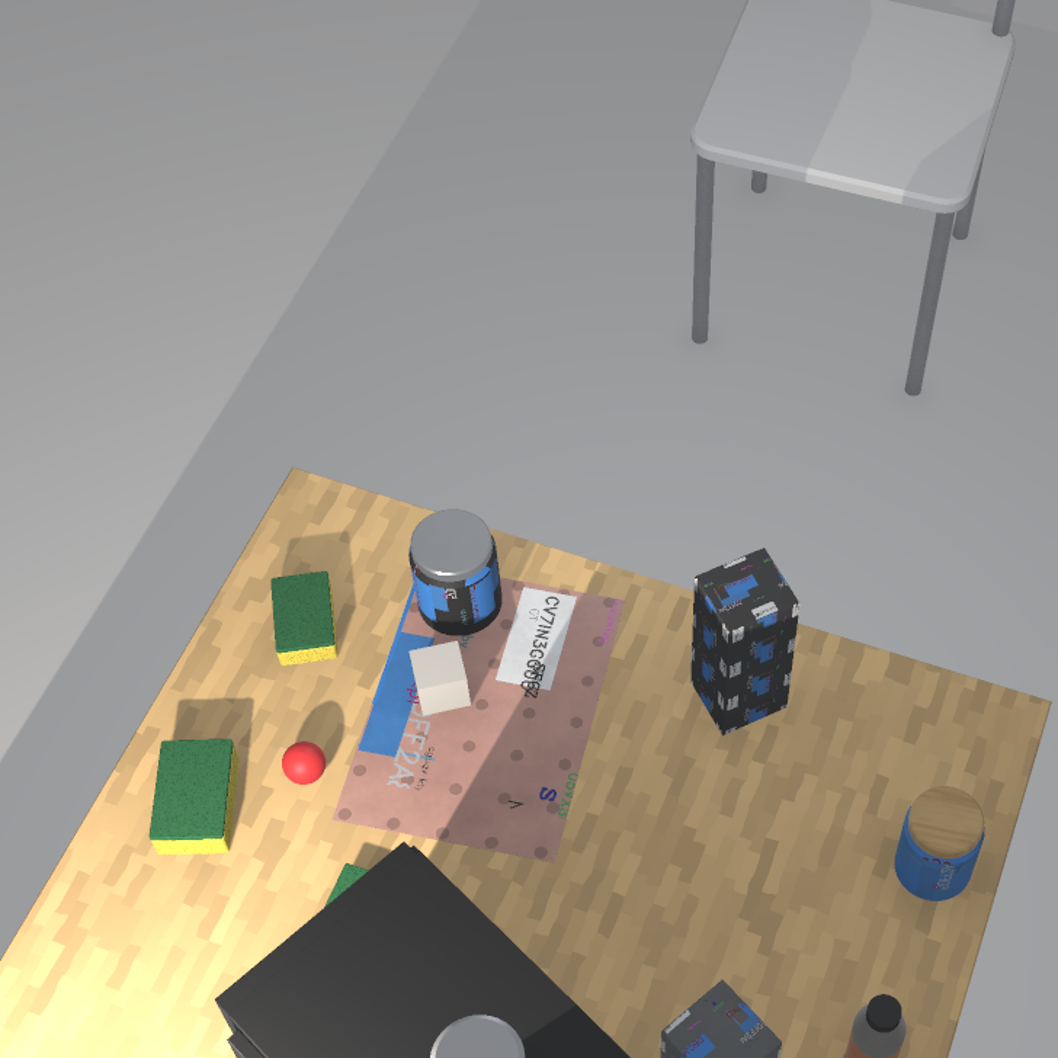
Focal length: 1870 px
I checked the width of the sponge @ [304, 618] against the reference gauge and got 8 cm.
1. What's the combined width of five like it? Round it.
40 cm.
